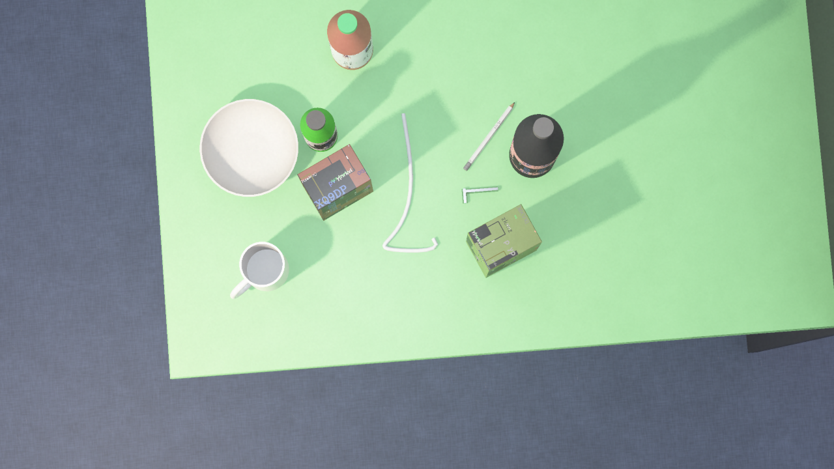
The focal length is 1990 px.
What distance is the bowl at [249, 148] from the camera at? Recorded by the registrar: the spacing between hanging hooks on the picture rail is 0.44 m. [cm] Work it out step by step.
Real size: about 15.7 cm
Opposite edges: (200, 147), (298, 147)
Apparent size = 298 - 200 = 98 px
Depth = focal length * real size / apparent size = 1990 * 15.7 / 98 = 318.8 cm
